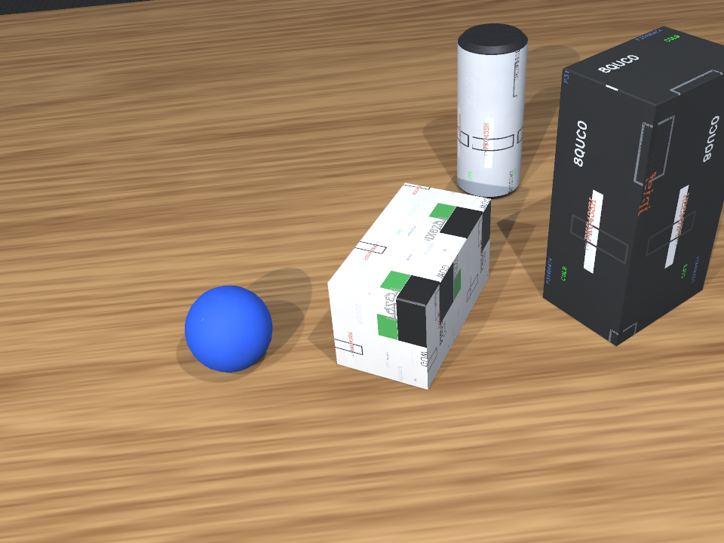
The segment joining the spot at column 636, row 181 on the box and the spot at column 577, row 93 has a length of 6.1 cm.
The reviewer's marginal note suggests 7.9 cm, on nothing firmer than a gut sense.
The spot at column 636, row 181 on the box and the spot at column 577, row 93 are 6.1 cm apart.
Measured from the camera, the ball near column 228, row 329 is 51 cm away.
